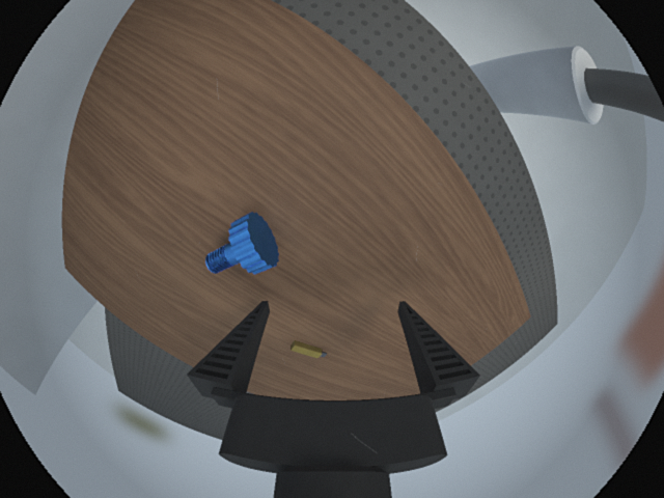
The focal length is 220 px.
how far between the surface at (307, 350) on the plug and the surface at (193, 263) 5.5 inches
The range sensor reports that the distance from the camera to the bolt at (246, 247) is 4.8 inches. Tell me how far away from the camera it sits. 4.8 inches
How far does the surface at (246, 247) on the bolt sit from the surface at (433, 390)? 5.1 inches
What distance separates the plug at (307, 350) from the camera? 8.5 inches
